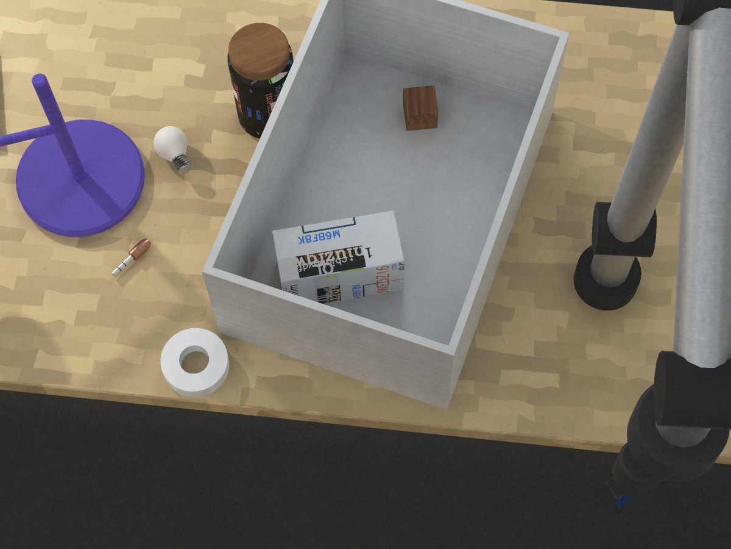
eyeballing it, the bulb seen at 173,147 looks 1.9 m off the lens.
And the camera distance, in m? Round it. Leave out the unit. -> 1.7
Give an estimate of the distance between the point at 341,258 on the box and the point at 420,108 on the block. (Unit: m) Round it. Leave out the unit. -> 0.2
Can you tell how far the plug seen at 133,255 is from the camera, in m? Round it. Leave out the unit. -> 1.6
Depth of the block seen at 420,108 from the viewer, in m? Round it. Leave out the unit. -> 1.7
